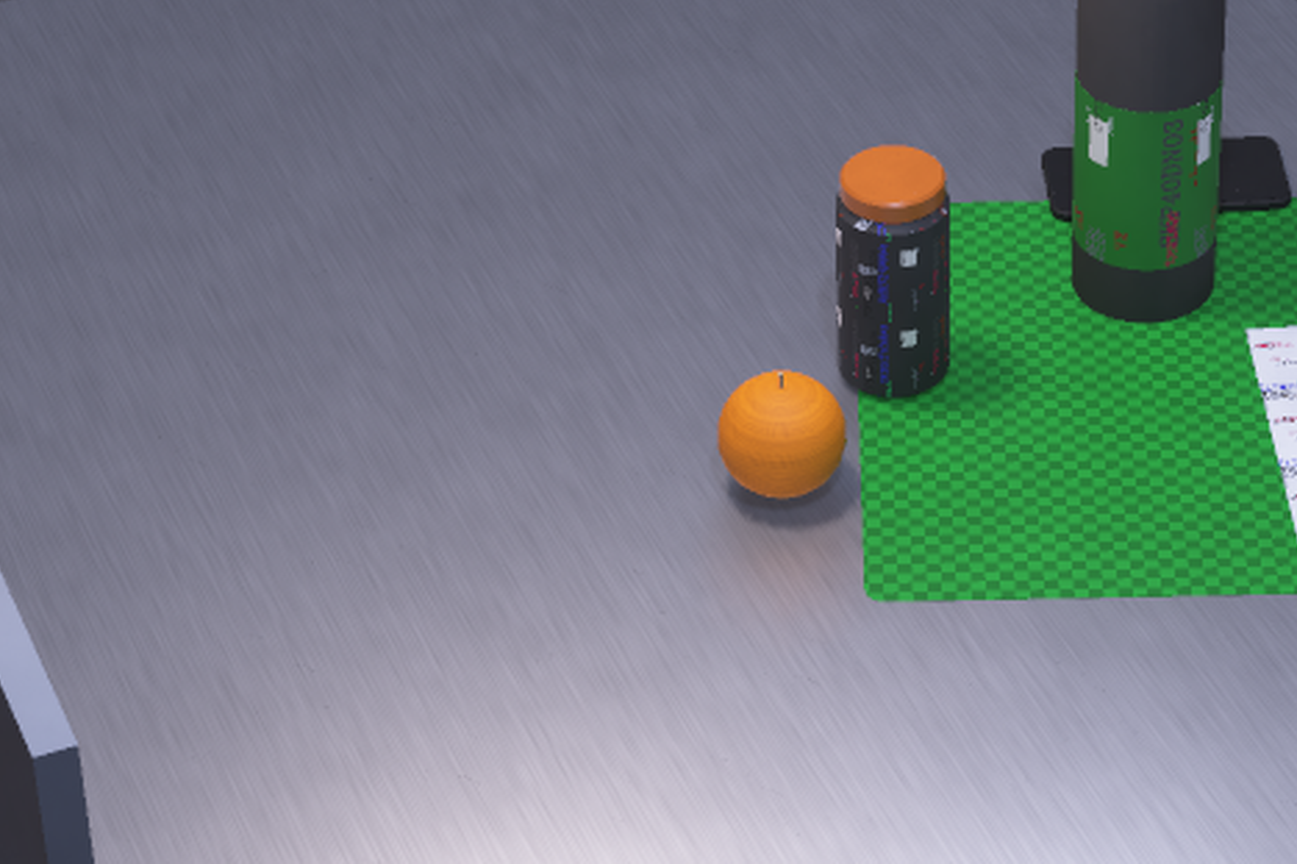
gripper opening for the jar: 0.07 m
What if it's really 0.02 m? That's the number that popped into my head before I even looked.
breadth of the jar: 0.07 m
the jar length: 0.15 m
